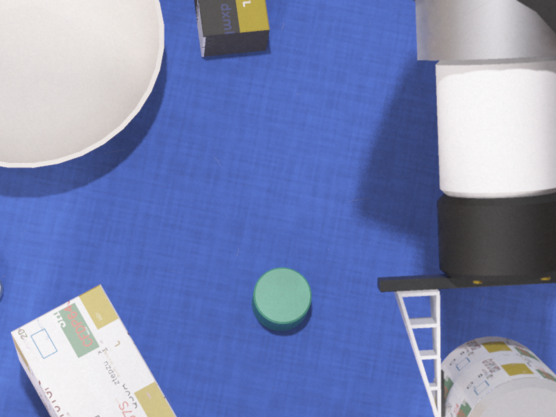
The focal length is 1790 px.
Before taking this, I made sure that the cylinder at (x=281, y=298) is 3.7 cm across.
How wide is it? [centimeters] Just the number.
3.7

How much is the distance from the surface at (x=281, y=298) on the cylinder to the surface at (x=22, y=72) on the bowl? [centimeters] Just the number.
22.8

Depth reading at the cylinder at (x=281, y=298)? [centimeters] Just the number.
112

